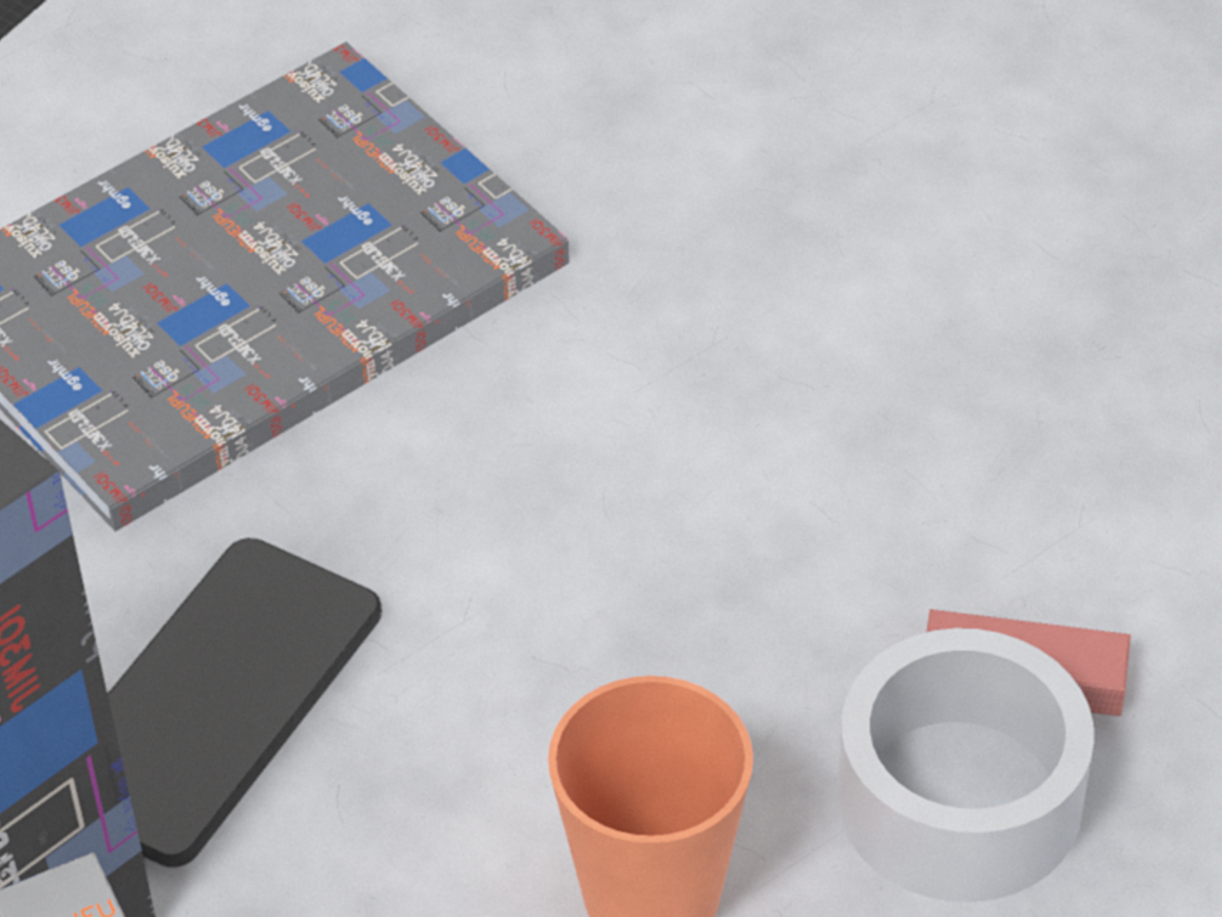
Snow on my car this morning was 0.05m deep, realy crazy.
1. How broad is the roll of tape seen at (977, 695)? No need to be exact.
approximately 0.1m
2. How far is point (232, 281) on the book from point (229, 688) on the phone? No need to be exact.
approximately 0.2m
